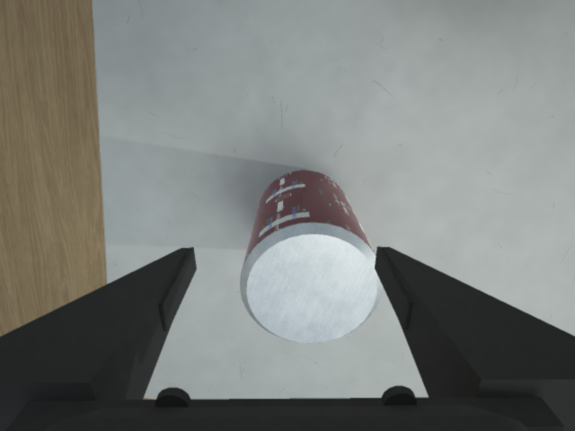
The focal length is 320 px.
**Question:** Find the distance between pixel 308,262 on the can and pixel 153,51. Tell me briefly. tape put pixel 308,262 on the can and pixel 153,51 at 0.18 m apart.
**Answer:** I get 0.18 m.

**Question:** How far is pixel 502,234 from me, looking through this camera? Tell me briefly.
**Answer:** 0.266 m.

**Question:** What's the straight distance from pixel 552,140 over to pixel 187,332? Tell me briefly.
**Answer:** It comes to 0.348 m.

